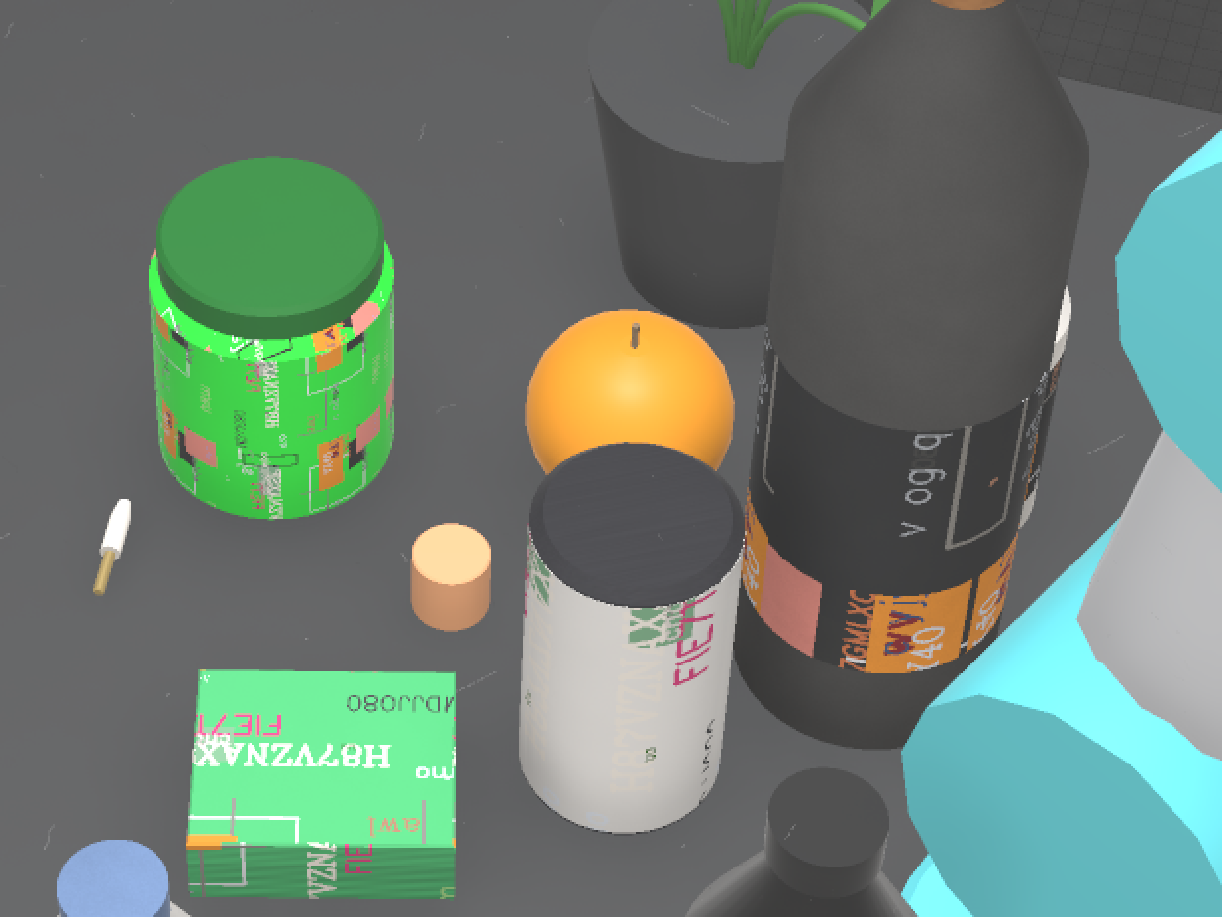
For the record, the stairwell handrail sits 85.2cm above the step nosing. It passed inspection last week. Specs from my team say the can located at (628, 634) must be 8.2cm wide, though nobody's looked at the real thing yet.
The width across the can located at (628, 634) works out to 6.4cm.
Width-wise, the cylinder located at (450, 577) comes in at 2.6cm.
